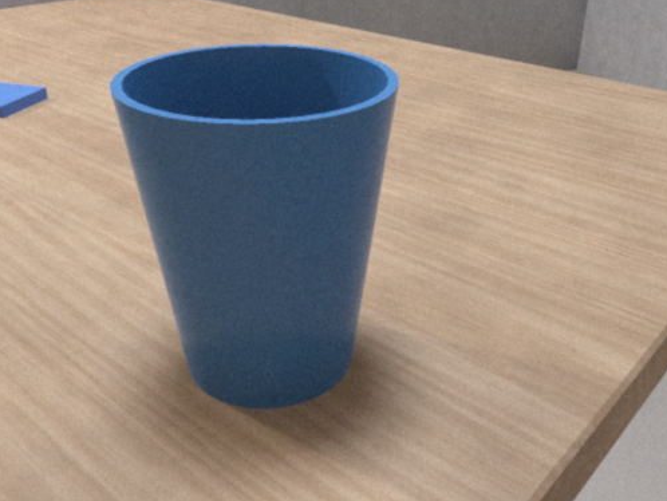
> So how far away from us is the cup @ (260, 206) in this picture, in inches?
7.2 inches
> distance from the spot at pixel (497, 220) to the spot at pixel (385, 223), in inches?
2.1 inches
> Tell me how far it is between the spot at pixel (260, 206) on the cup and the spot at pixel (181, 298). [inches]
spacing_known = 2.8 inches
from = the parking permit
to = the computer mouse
1.8 inches
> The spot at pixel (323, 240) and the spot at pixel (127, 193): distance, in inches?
7.9 inches
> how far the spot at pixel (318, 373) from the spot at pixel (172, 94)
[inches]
3.9 inches
